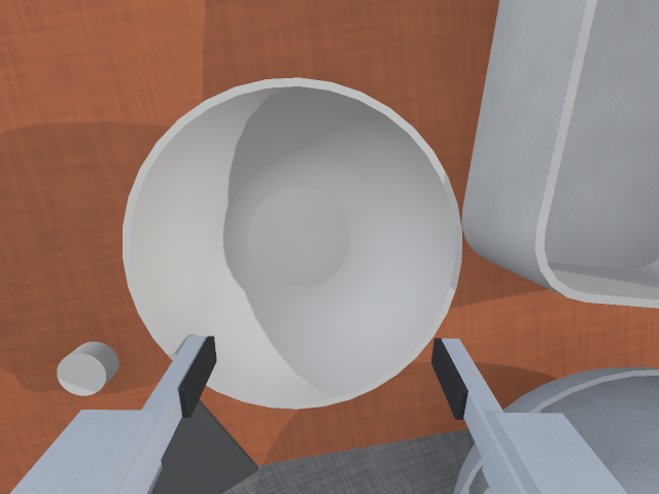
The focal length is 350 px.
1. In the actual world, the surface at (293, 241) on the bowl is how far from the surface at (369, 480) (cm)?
Around 16.4 centimeters, point to point.
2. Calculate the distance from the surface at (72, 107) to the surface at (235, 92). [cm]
Estimated: 10 centimeters.
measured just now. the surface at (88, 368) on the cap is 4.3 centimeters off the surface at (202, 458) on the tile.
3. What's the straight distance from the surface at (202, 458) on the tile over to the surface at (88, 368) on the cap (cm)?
Straight line: 4.3 centimeters.
